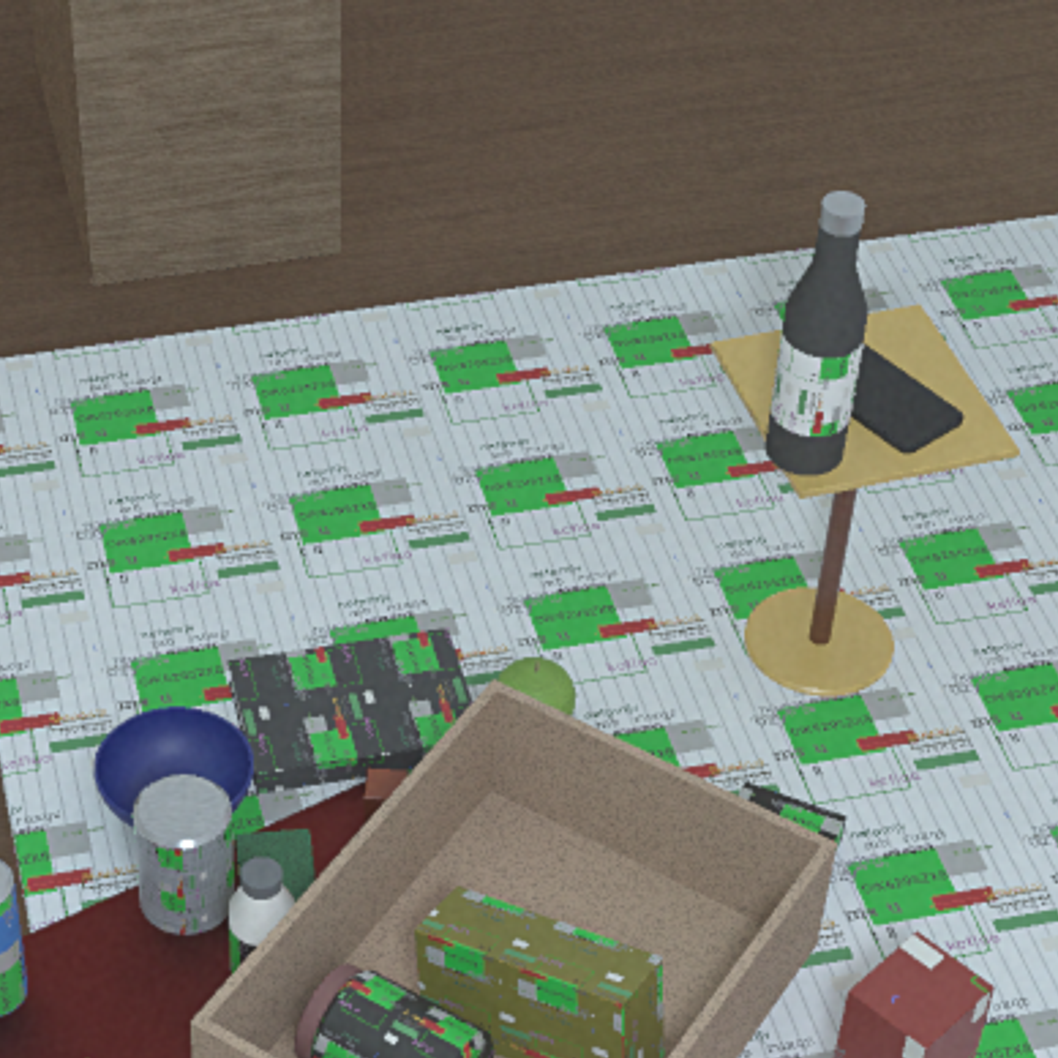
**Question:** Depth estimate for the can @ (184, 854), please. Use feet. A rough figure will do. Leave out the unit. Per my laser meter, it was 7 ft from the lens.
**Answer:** 7

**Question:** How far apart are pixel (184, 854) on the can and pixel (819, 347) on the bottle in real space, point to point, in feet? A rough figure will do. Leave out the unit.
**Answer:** 2

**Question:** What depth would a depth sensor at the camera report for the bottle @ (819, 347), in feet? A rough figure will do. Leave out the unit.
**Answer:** 7

